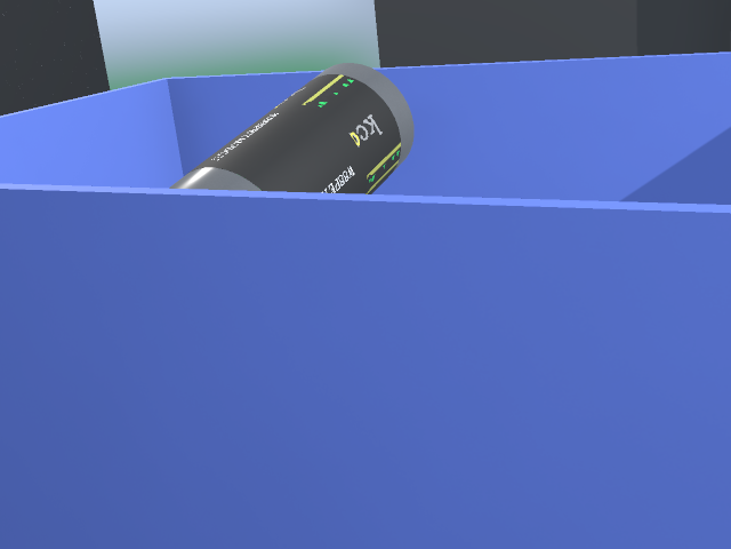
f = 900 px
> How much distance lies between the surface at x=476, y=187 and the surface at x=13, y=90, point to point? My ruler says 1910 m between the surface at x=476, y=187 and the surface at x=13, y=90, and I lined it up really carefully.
1910 m can't be right. It looks like about 1910 millimeters.
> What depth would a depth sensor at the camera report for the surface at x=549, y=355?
It's roughly 204 millimeters from the lens.
